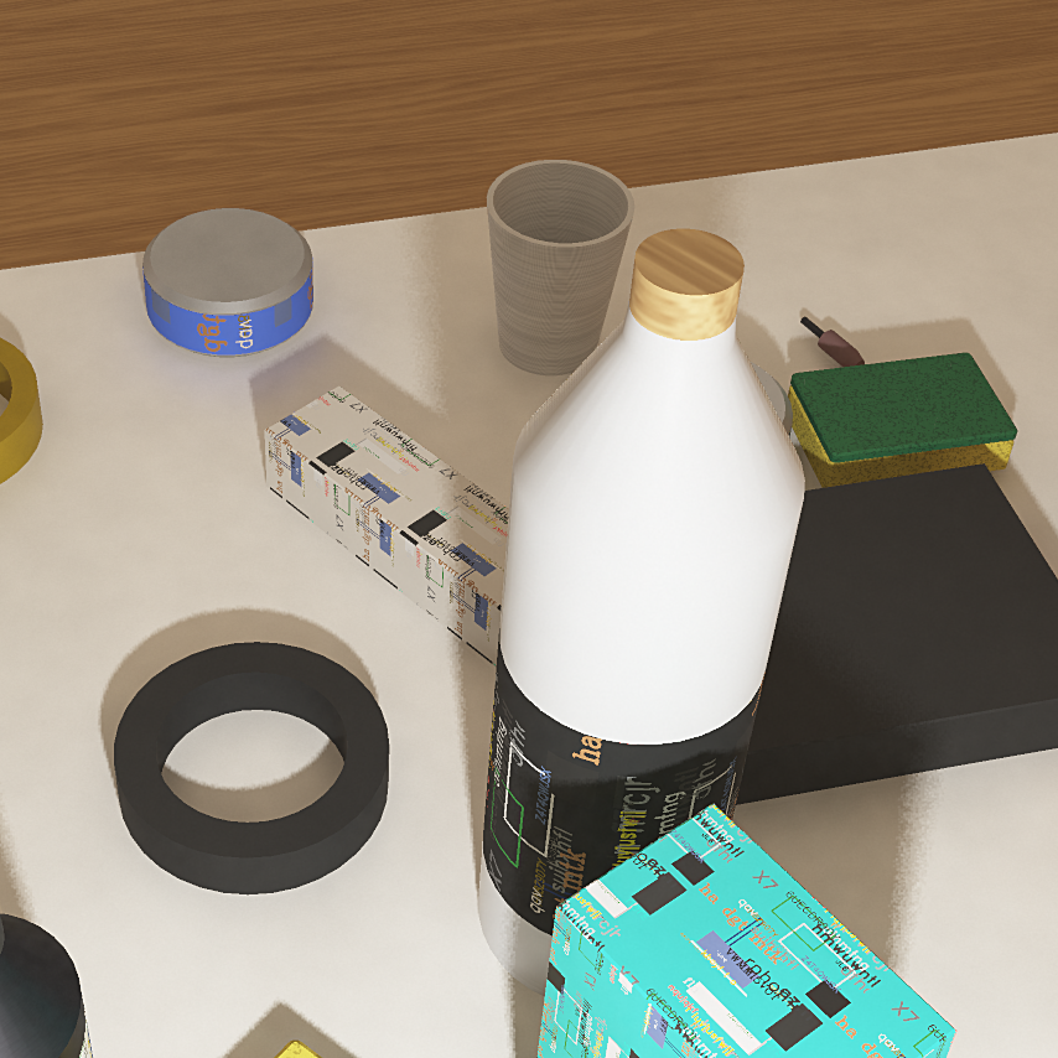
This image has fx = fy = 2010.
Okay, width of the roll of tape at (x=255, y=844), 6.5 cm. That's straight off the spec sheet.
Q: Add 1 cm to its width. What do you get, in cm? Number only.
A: 7.5
